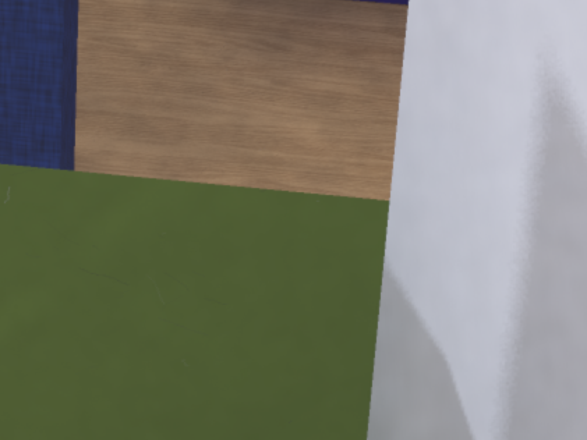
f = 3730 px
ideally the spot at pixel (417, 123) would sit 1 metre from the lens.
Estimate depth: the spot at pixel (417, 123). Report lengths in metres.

About 1.29 metres.

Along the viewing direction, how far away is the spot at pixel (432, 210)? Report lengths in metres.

About 1.28 metres.

